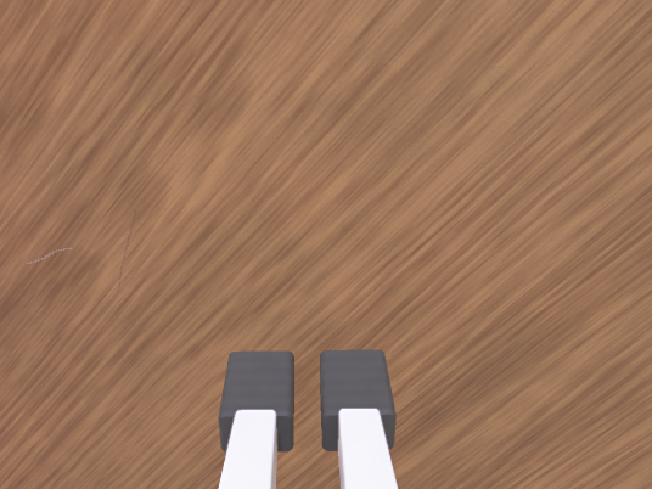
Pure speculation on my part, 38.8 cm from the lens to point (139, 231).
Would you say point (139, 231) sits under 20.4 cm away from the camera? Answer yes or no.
No
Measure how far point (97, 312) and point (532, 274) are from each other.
About 22 cm.
